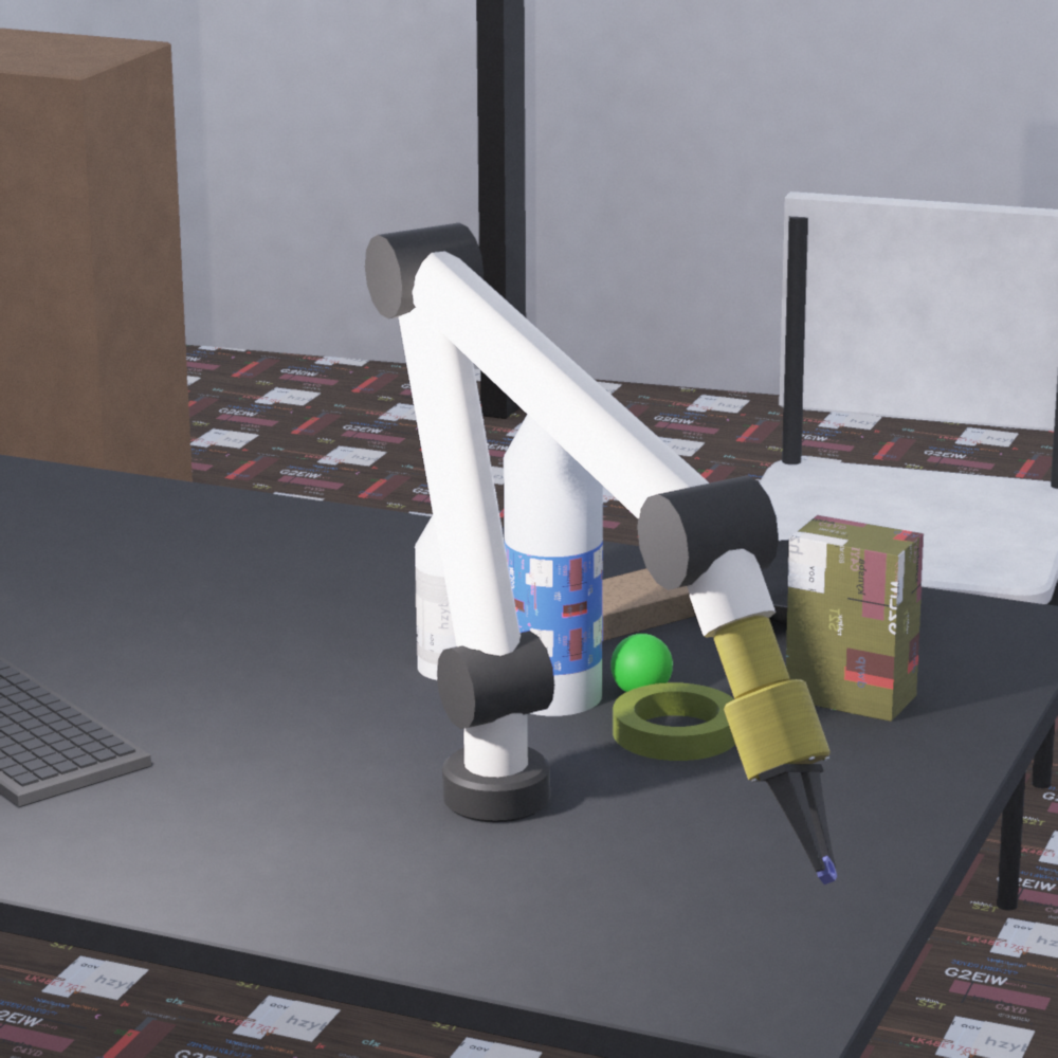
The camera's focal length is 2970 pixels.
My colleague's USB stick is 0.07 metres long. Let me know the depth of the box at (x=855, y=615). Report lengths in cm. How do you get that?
Actual size ≈ 17.3 cm
Edges: (848, 712), (857, 522)
Size in the image = sqrt((857 - 848)^2 + (712 - 522)^2) = 190 px
Depth = focal length * actual size / size in the image = 2970 * 17.3 / 190 = 270.4 cm
